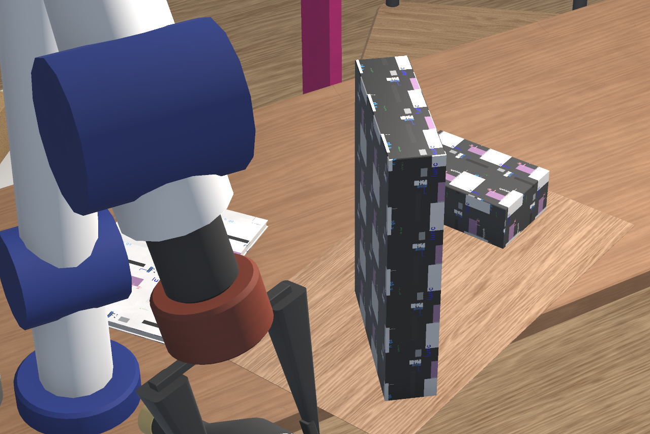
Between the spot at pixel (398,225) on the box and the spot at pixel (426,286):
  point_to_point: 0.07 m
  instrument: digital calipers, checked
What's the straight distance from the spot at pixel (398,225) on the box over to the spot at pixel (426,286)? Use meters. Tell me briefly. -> I get 0.07 m.
